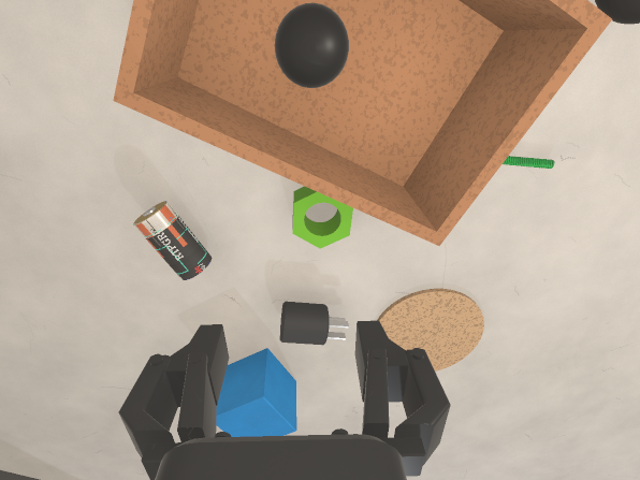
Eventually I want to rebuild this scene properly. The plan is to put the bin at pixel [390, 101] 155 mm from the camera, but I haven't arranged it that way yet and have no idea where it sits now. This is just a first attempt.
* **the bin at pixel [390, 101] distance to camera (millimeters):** 217
